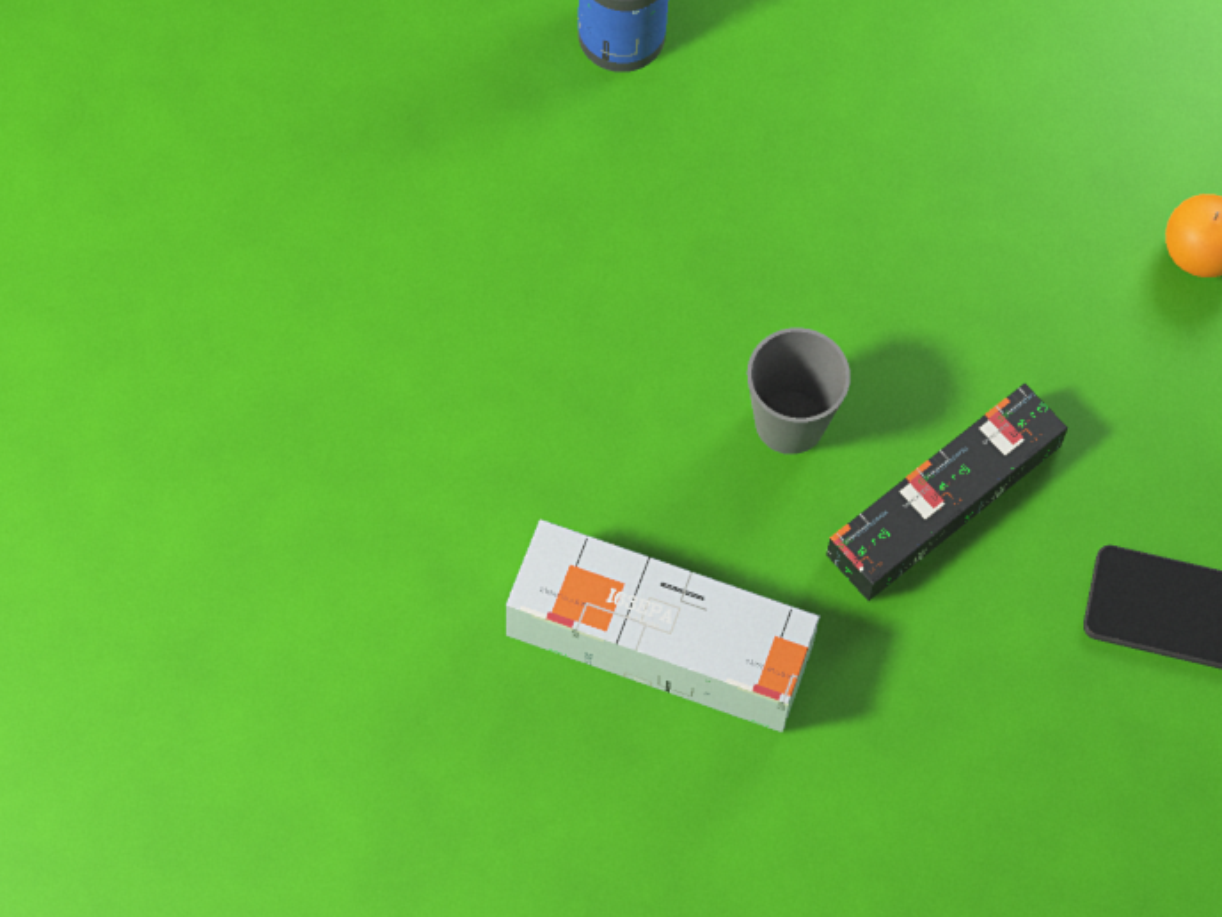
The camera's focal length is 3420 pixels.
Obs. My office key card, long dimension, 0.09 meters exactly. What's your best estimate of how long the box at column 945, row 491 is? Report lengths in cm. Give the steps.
Distance from the camera ~ 249.2 cm
Edges: (844, 573), (1048, 408)
Size in pixels = sqrt((1048 - 844)**2 + (573 - 408)**2) = 262 px
Real size = distance from the camera * size in pixels / focal length = 249.2 * 262 / 3420 = 19.1 cm
